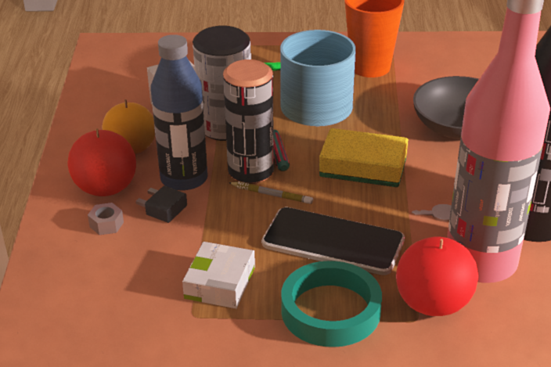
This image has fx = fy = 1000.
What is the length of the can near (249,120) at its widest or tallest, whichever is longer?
13.9 centimetres.
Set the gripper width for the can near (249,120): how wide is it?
5.1 centimetres.
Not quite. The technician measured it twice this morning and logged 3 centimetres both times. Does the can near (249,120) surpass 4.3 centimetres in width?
No.
